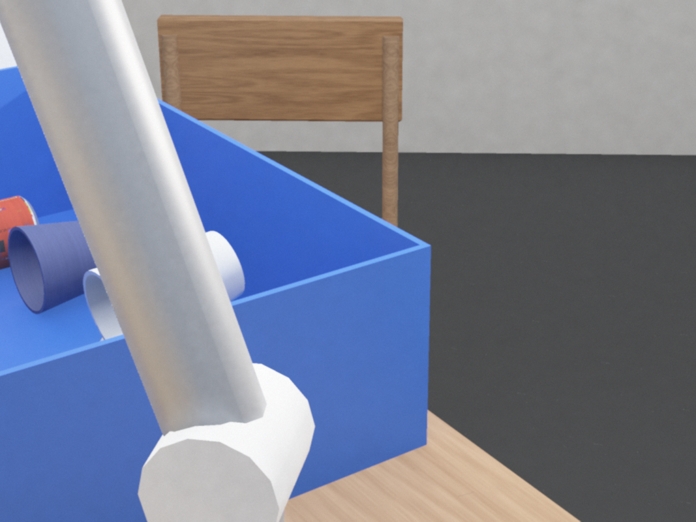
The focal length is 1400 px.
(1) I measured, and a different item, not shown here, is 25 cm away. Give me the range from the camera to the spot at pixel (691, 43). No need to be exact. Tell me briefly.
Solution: Estimated at 405 cm.
